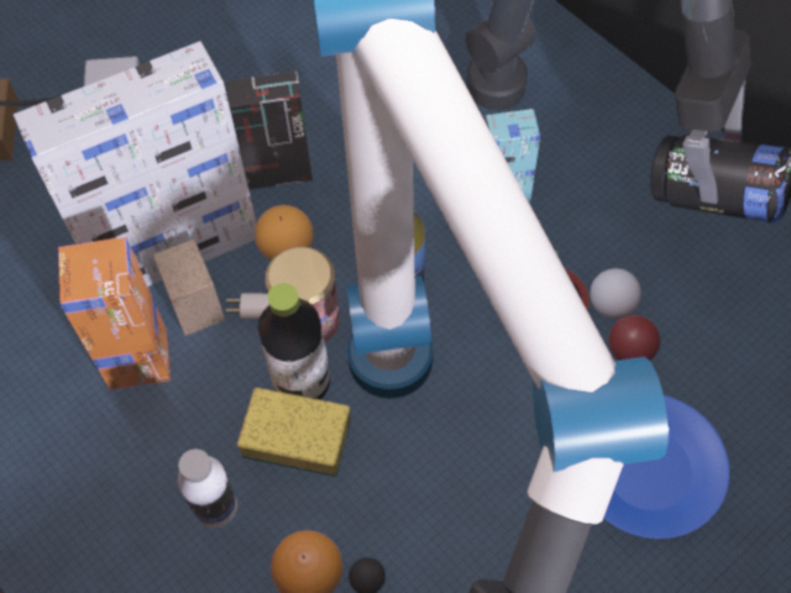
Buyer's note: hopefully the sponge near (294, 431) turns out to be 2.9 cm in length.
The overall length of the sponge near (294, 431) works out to 11 cm.
